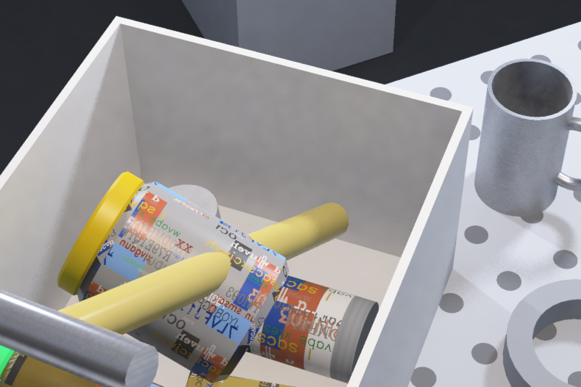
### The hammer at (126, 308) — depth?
~699 millimeters

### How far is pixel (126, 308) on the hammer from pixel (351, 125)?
~266 millimeters

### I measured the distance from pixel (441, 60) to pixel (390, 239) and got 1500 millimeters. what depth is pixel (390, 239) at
~1006 millimeters

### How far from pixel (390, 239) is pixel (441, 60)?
1500 millimeters

